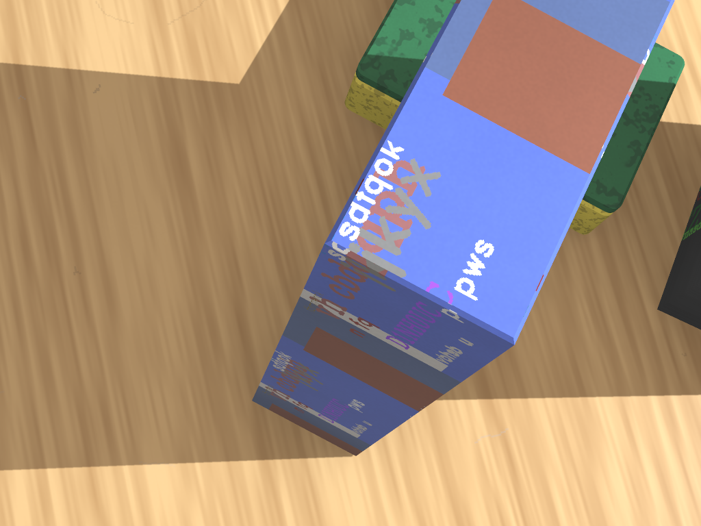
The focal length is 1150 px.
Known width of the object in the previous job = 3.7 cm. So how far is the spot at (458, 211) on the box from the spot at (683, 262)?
Around 20.2 cm, point to point.
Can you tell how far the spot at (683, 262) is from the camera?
Somewhere near 37.9 cm.
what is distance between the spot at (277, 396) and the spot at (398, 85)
Around 10.4 cm.
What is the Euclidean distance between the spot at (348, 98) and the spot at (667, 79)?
Estimated: 10.4 cm.
